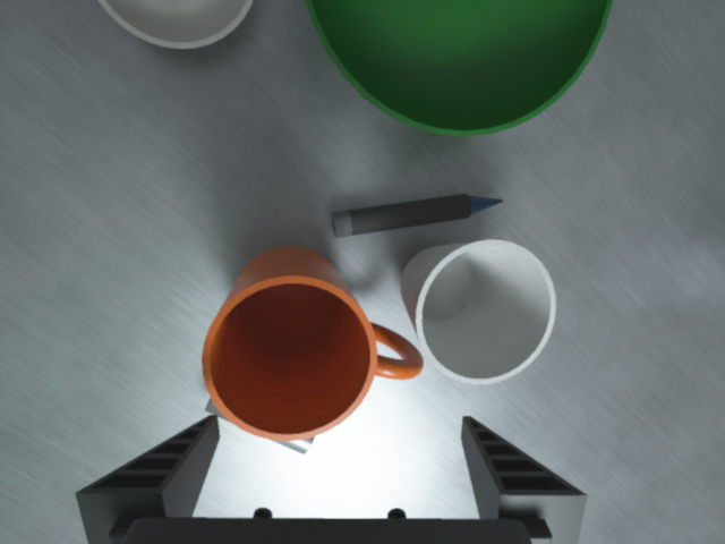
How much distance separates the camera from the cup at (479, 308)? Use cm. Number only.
28.8
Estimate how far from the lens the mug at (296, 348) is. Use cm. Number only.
28.5
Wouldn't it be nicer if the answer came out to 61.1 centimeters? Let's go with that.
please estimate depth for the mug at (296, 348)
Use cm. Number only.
28.5
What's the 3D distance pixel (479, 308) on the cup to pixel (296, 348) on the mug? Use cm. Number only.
12.3
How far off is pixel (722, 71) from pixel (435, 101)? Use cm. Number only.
21.8
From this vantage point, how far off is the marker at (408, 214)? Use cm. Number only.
27
